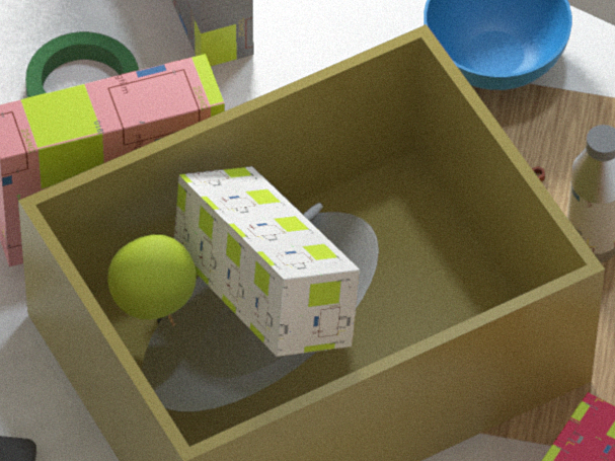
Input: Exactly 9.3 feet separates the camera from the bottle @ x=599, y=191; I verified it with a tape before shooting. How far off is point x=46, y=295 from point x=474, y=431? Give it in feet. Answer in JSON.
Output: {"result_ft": 1}
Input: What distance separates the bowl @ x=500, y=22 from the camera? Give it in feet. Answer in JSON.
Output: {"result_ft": 9.9}
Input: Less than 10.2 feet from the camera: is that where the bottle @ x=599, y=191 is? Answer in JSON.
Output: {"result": true}
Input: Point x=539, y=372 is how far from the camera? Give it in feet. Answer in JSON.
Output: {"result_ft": 9.2}
